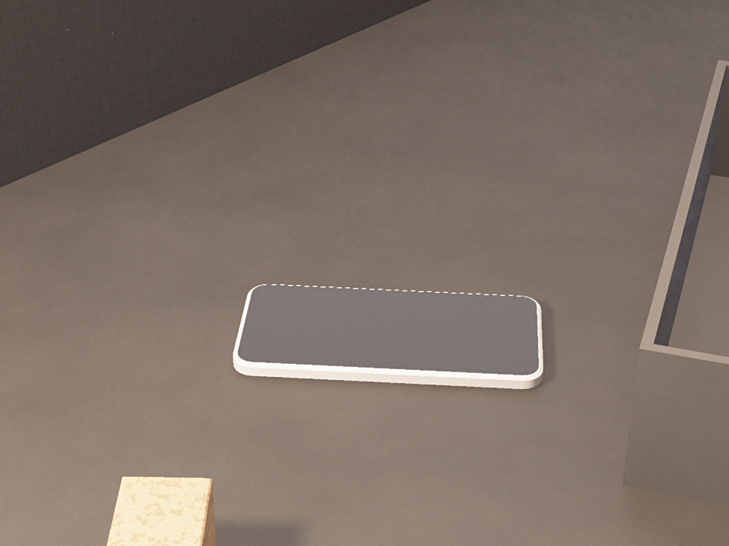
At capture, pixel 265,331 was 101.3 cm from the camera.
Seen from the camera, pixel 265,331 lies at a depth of 101.3 cm.
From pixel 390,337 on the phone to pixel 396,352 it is 1.7 cm.
